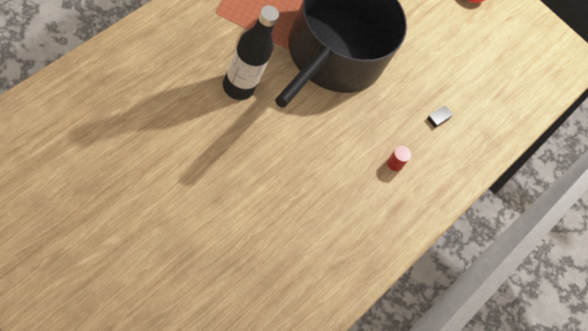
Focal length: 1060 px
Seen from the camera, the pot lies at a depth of 6.7 ft.
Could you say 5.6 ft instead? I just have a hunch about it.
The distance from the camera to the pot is 6.7 ft.
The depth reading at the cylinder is 6.2 ft.
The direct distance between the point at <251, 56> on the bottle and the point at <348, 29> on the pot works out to 1.1 ft.
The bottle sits 5.9 ft from the camera.
